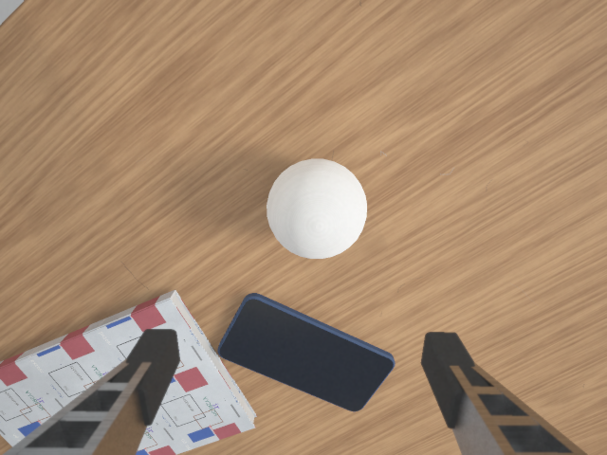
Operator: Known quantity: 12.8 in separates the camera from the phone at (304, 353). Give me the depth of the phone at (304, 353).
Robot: 12.8 in
